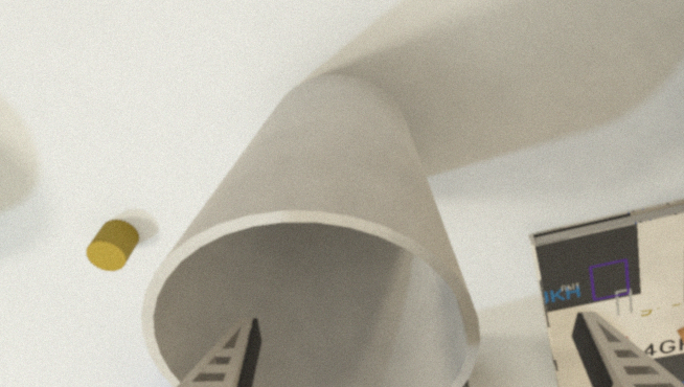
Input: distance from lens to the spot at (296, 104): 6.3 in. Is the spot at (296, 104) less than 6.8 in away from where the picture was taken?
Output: Yes
